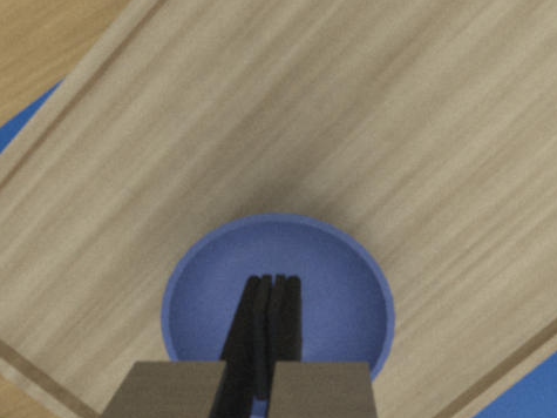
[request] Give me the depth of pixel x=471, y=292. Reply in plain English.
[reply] Relative to the camera, pixel x=471, y=292 sits at a depth of 18.8 cm.
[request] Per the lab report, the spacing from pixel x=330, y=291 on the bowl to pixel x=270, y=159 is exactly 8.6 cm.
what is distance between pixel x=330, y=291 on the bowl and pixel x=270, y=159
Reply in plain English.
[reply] Measured point to point, pixel x=330, y=291 on the bowl and pixel x=270, y=159 are 8.6 cm apart.
